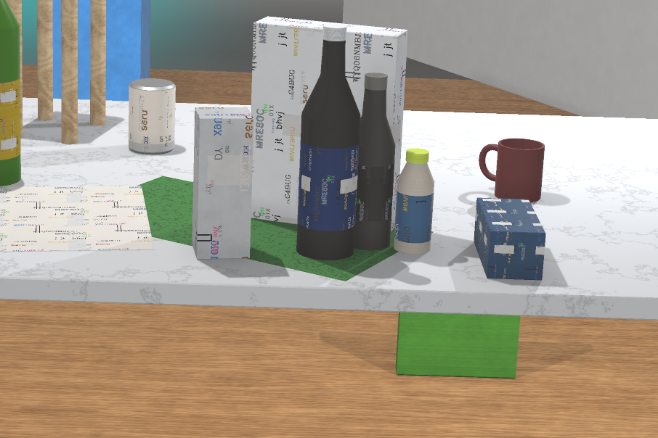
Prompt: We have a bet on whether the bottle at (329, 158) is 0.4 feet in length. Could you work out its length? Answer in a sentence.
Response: The span of the bottle at (329, 158) along its longest direction is 1 foot.

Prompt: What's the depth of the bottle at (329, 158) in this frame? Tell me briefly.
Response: The depth of the bottle at (329, 158) is 6.6 feet.

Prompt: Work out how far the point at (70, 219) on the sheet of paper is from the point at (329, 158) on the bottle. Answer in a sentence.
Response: A straight line from the point at (70, 219) on the sheet of paper to the point at (329, 158) on the bottle would be 1.3 feet long.

